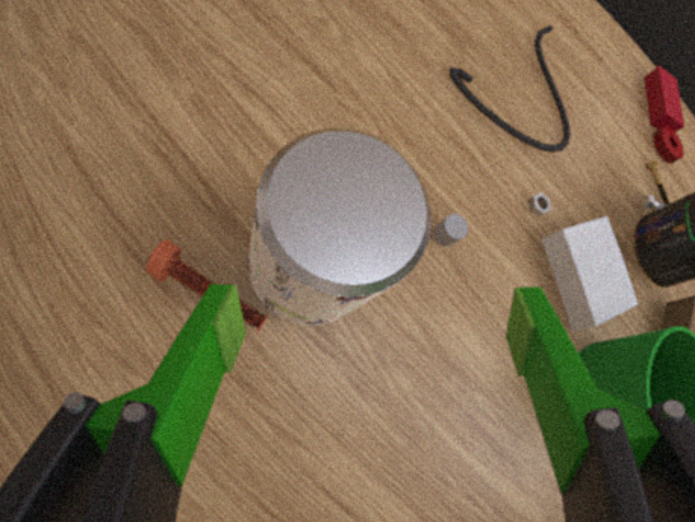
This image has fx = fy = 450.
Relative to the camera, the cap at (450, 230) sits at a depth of 0.292 m.
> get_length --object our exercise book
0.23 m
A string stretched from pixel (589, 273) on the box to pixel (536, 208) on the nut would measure 0.066 m.
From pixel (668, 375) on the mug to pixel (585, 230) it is 0.136 m.
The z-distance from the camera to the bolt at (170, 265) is 0.247 m.
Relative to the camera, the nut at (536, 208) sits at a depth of 0.329 m.
